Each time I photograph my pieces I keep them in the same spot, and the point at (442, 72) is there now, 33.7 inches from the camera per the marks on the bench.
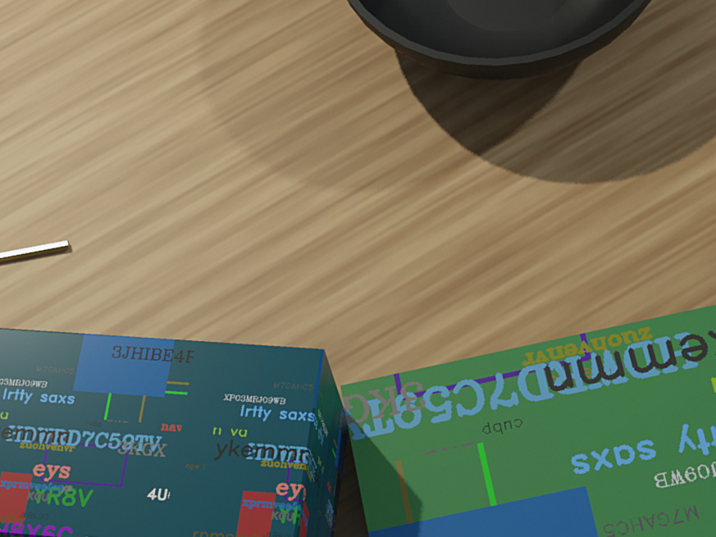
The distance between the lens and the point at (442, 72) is 33.7 inches.
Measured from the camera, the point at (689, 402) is 30.1 inches away.
